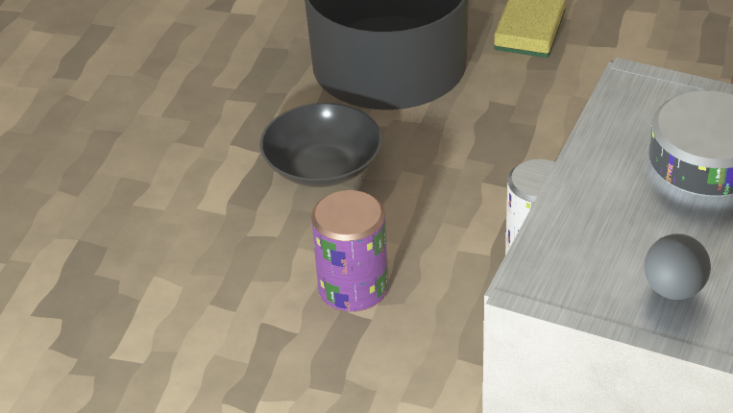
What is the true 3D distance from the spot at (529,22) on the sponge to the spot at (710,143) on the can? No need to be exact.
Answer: 0.85 m
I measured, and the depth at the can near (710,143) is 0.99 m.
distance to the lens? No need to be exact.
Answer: 0.99 m
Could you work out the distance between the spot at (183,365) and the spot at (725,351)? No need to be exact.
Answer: 0.69 m
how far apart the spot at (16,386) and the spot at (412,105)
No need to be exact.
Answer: 0.58 m
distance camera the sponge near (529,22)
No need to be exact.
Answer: 1.82 m
